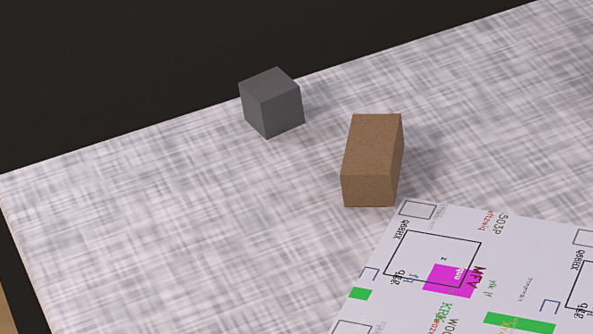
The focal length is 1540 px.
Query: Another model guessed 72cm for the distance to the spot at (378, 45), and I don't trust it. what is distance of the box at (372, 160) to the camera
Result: 103cm.
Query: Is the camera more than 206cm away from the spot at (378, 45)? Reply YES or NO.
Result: NO.
